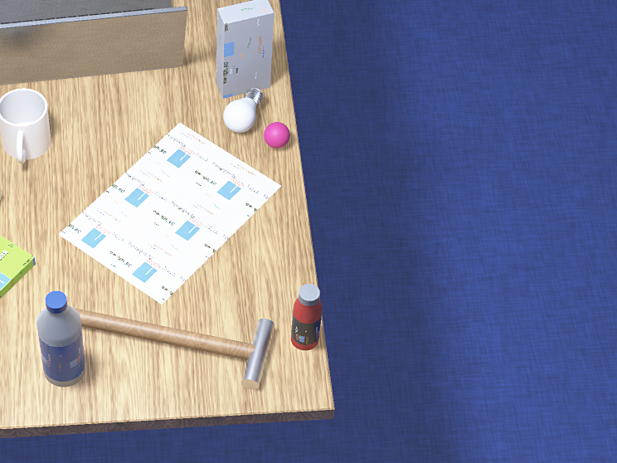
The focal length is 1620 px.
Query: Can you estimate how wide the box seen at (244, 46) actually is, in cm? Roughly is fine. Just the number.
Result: 9
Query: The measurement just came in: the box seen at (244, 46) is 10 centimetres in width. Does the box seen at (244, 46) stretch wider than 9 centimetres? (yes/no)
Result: Yes.
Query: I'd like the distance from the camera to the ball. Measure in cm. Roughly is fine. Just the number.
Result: 288
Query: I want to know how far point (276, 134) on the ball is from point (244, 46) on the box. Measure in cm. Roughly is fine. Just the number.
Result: 17
